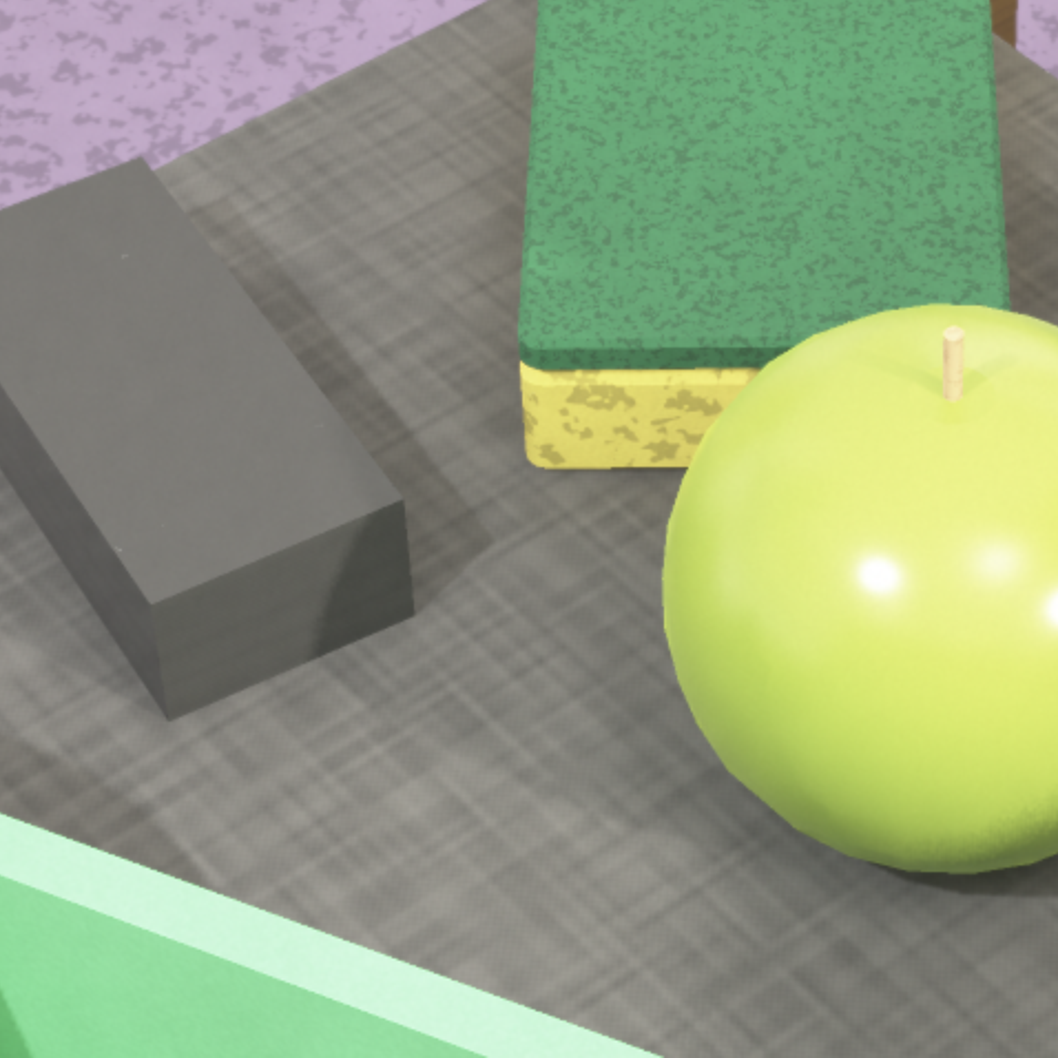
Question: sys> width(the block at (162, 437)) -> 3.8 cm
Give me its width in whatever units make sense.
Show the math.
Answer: Physical size = 3.8 cm (given)
So the width is 3.8 cm.
